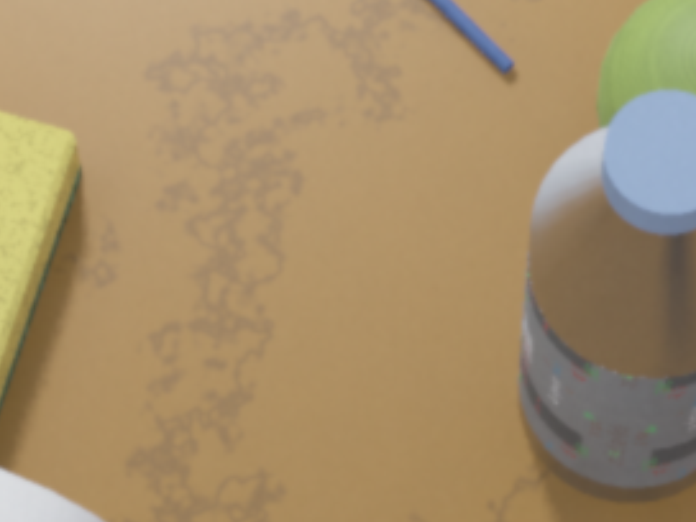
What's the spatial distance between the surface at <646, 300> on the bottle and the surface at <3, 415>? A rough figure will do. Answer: Straight line: 22 cm.
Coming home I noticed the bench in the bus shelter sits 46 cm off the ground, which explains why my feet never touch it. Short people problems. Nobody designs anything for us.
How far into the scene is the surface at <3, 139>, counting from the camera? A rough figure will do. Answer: It's about 104 cm away.
